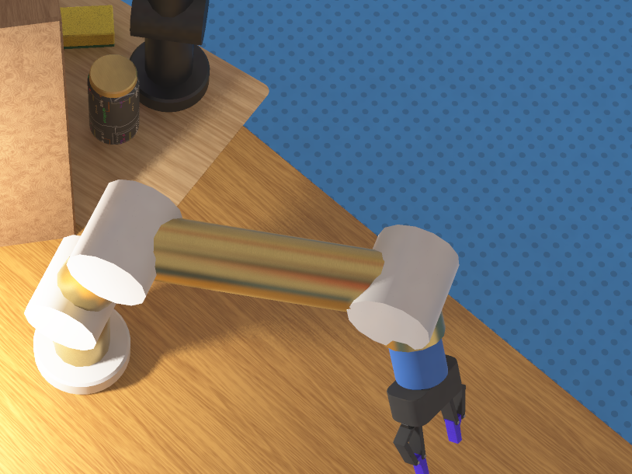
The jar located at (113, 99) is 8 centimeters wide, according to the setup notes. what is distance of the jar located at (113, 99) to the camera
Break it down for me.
Actual span = 8.0 cm (from the question)
Edges: (88, 99), (138, 99)
Span in the image = 138 - 88 = 50 px
Focal length: about 1610 px
Distance from the camera = focal length * actual span / span in the image = 1610 * 8.0 / 50 = 257.6 cm
